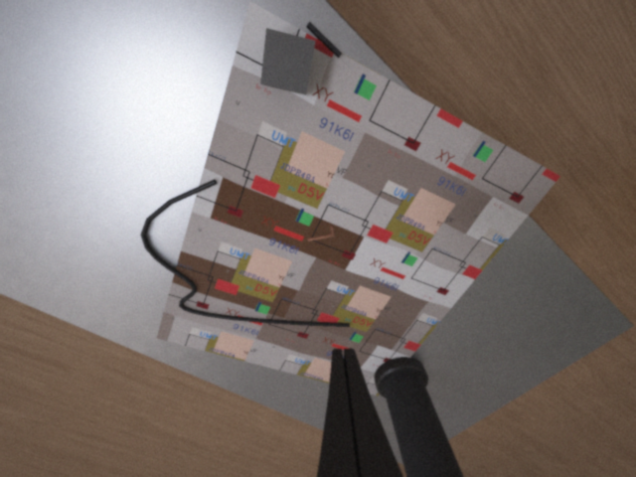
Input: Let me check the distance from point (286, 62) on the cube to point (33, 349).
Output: 174.2 cm.
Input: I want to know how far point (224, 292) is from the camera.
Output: 39.5 cm.
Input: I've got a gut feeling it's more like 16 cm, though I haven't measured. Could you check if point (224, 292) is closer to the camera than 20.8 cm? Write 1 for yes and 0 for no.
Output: 0
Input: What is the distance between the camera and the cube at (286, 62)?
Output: 24 cm.
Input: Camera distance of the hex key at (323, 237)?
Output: 35.9 cm.
